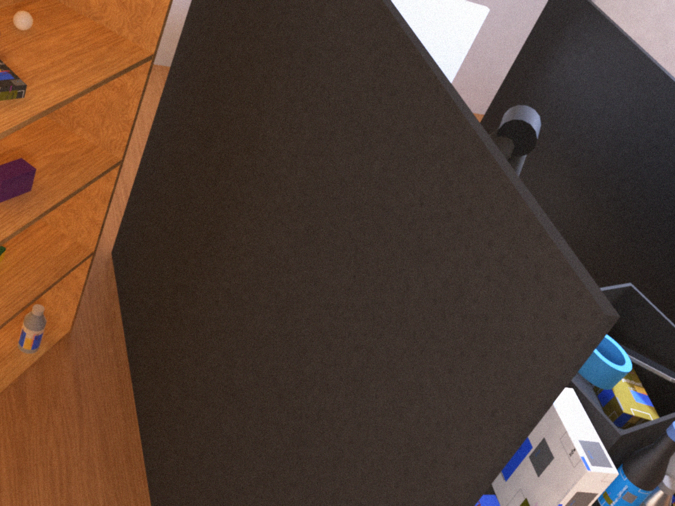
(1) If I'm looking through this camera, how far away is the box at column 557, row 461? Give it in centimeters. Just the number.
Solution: 133.9
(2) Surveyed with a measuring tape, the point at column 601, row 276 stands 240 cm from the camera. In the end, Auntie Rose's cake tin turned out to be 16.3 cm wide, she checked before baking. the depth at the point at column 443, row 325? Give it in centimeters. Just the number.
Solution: 118.3
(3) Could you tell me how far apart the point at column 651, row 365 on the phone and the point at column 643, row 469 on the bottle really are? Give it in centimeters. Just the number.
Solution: 30.1
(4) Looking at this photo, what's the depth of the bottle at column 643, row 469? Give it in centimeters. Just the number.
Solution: 142.4
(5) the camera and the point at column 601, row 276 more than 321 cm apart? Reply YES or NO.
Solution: NO
